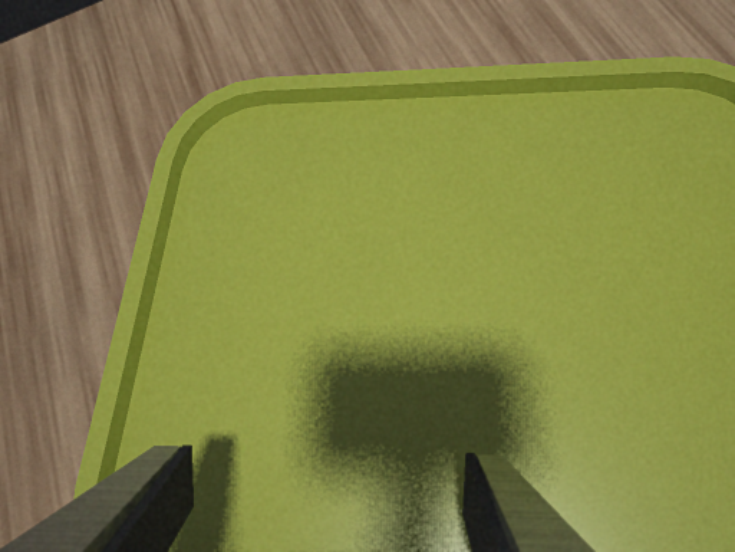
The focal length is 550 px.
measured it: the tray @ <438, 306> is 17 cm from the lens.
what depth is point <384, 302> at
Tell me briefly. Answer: The depth is 17.3 cm.
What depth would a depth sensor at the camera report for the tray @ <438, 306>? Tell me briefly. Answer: 17 cm, going by the figure you gave.
